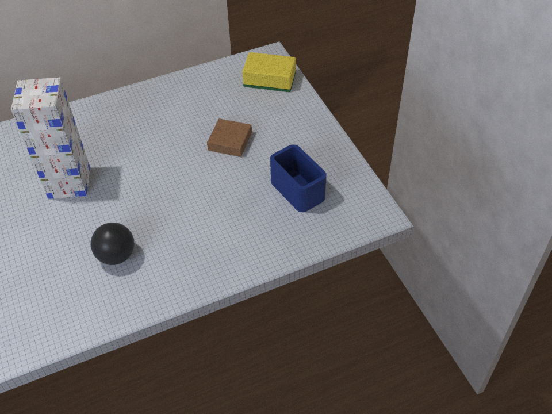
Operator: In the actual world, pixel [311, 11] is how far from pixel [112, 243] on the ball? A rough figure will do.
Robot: The distance from pixel [112, 243] on the ball to pixel [311, 11] is 226 centimetres.
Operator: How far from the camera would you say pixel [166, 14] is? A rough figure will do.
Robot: The camera is separated from pixel [166, 14] by 173 centimetres.
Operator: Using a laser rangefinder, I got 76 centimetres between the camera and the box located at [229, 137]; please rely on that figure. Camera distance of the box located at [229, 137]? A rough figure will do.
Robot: The distance from the camera to the box located at [229, 137] is 76 centimetres.
